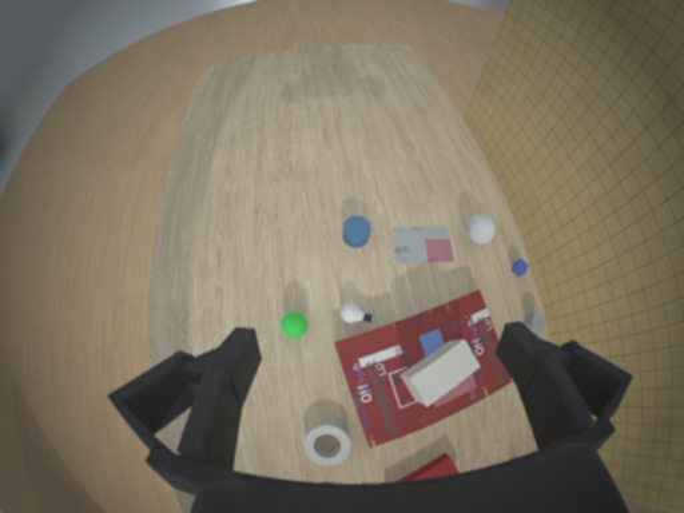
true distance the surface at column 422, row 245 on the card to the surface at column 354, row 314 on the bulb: 5.5 in
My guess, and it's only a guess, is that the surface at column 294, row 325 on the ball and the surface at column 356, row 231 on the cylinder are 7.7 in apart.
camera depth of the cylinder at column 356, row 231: 13.3 in
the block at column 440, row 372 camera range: 9.3 in
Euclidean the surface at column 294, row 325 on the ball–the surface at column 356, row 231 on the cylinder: 5.5 in
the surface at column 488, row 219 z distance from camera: 13 in
